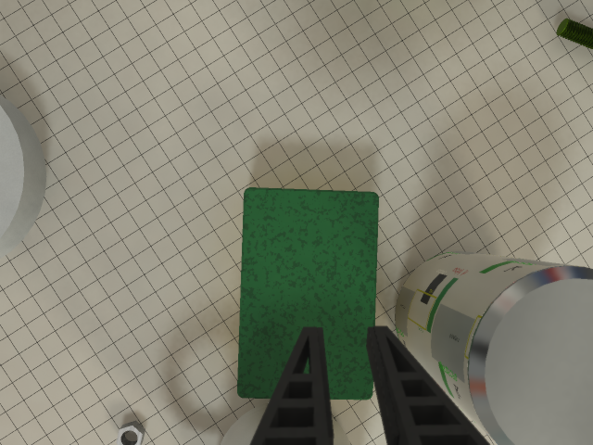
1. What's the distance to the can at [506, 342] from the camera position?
Around 0.166 meters.
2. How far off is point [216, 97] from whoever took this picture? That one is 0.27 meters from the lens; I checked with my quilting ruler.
0.27 meters from the camera.
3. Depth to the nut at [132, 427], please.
0.26 meters from the camera.
